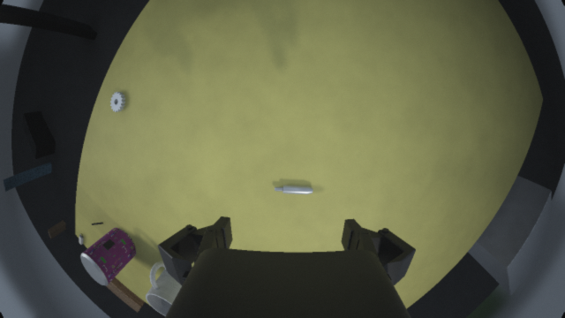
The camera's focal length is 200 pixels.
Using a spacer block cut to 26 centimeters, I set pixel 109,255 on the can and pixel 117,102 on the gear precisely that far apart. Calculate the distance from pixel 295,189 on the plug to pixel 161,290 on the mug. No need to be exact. Roughly 28 centimeters.
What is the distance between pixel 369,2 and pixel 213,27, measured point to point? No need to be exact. Roughly 21 centimeters.
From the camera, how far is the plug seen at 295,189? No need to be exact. Roughly 24 centimeters.
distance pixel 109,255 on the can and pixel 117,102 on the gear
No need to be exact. 26 centimeters.
